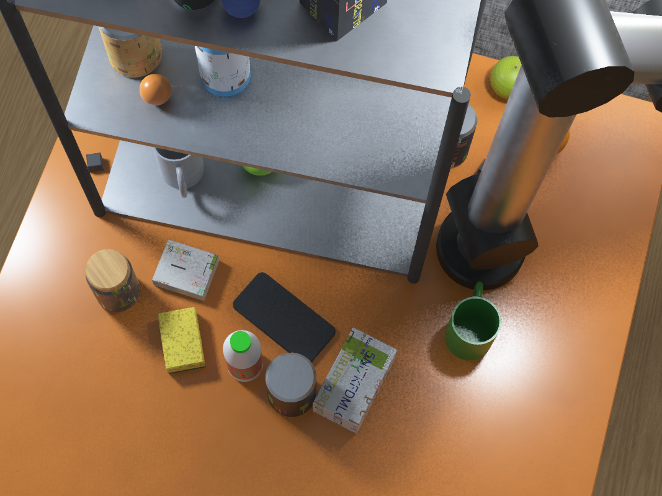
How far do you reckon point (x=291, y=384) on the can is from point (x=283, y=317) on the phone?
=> 0.17 meters.
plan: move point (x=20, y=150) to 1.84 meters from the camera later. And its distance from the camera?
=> 2.95 meters.
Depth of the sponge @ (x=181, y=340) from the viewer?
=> 1.81 meters.
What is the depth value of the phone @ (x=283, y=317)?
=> 1.84 meters.
